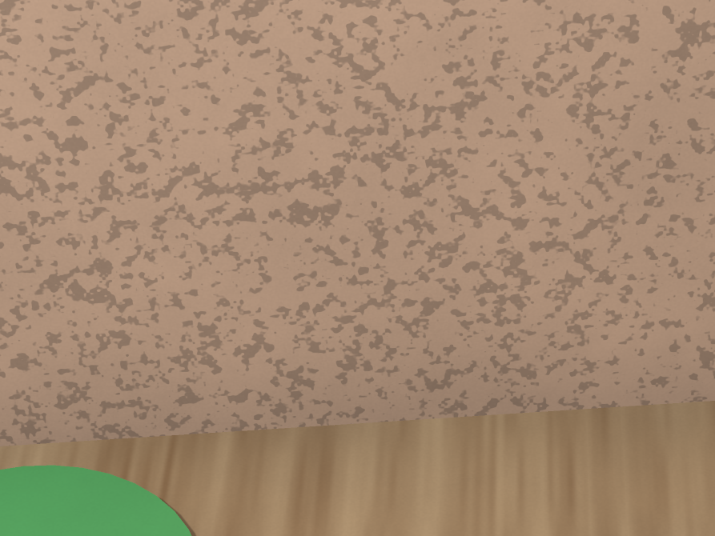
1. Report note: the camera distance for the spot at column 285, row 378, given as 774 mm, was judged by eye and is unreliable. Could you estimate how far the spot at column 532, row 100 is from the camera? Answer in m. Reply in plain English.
Depth: 0.598m.
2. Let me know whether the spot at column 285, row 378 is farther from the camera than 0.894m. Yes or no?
No.
